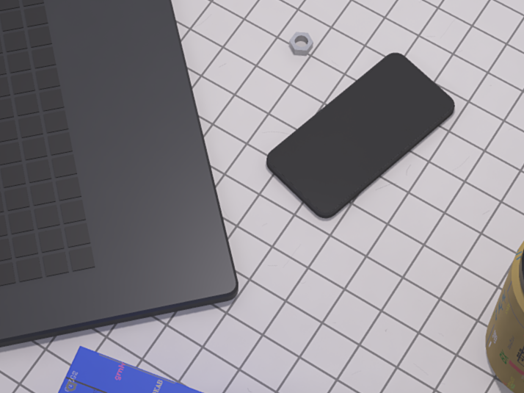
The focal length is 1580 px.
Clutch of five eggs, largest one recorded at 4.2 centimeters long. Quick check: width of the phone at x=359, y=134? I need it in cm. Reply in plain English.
Edge to edge, the phone at x=359, y=134 spans 6.8 cm.
